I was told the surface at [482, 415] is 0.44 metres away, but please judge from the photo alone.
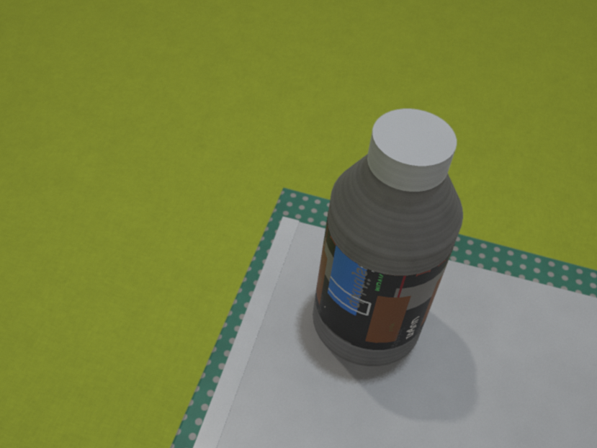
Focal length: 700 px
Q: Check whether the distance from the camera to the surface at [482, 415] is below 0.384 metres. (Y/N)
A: Y
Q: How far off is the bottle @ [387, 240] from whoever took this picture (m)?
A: roughly 0.261 metres
